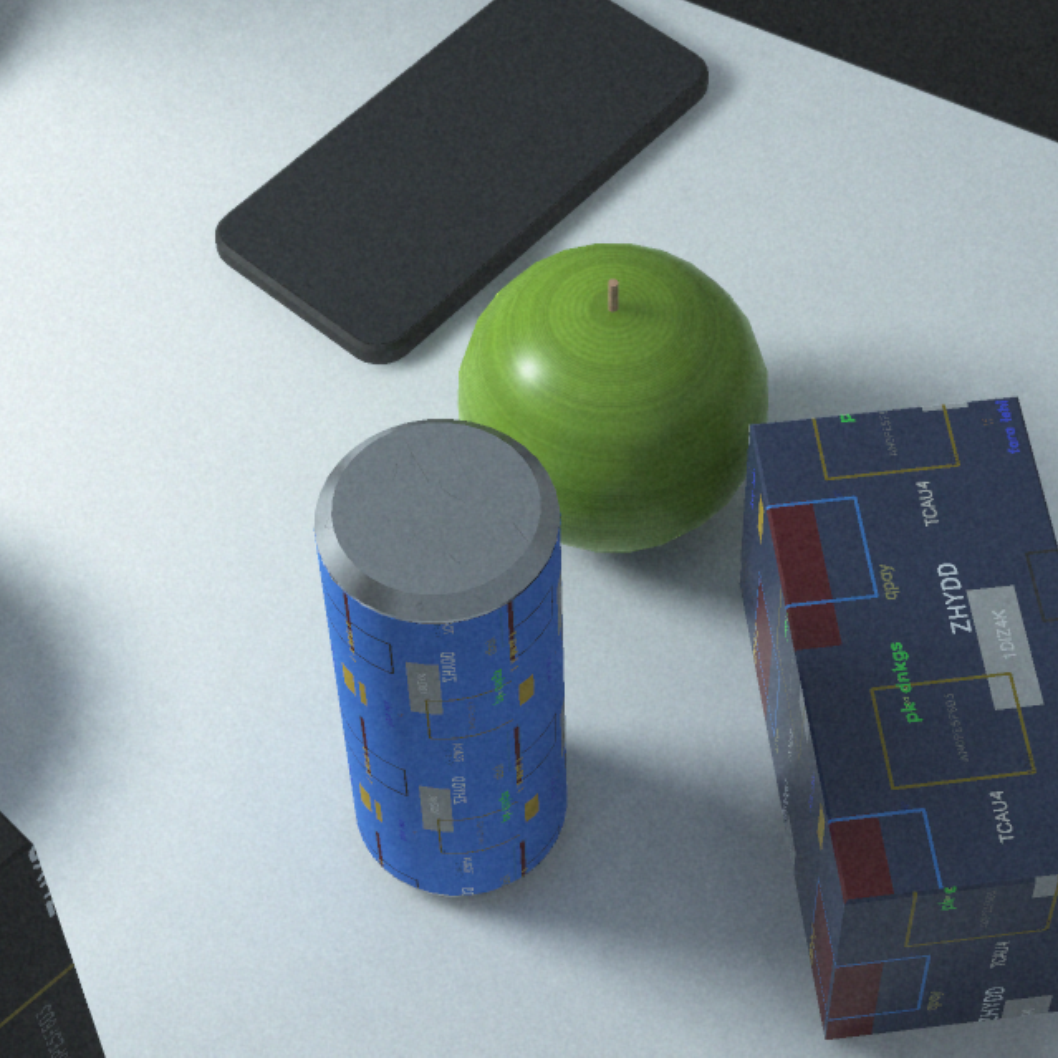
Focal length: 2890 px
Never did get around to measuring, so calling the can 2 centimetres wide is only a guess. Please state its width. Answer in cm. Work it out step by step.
Distance ≈ 64.5 cm
Opposite edges: (333, 660), (561, 655)
Size in the image = √((561 − 333)² + (660 − 655)²) = 228 px
True size = distance × size in the image ÷ focal length = 64.5 × 228 ÷ 2890 = 5.1 cm
